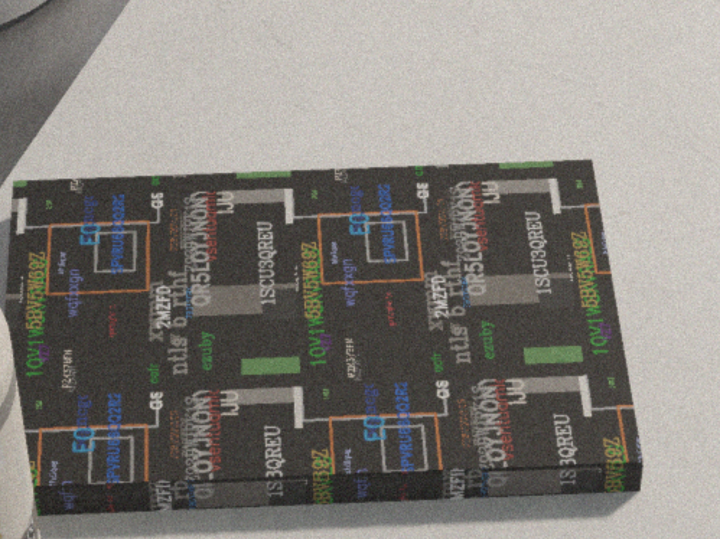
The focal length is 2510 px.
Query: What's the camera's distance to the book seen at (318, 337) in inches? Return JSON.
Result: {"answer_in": 31.1}
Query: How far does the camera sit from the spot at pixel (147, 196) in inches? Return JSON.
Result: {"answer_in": 32.9}
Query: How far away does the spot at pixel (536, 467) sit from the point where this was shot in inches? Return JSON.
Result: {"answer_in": 29.7}
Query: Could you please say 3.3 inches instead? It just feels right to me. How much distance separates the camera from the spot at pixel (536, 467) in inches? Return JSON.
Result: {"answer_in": 29.7}
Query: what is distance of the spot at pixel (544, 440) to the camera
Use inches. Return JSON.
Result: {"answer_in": 30}
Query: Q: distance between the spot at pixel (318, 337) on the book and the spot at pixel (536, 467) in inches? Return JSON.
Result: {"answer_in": 3.3}
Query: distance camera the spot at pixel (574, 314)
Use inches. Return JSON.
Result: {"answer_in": 31.4}
